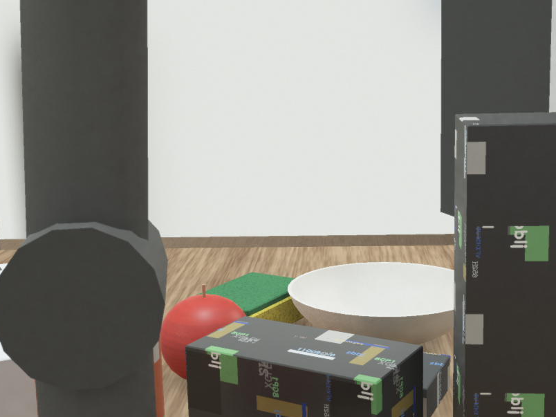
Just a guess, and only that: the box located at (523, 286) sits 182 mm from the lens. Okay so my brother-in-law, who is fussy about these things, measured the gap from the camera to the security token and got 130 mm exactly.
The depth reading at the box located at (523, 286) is 476 mm.
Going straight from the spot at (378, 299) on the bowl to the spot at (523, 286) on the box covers 351 mm.
